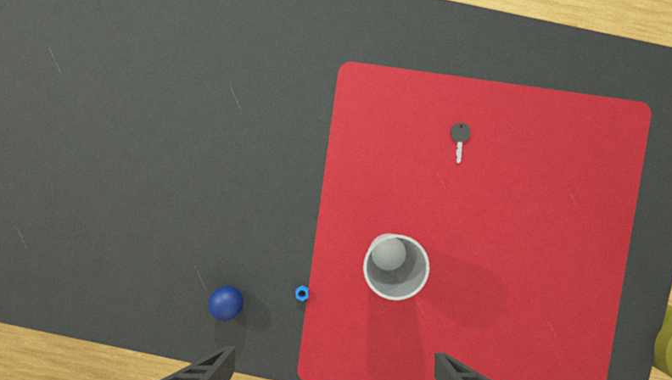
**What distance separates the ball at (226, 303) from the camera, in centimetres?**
44.9cm

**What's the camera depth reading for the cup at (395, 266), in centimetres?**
47.7cm

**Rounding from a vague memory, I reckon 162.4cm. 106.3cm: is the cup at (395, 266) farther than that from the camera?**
No

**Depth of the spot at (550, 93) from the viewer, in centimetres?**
46.7cm

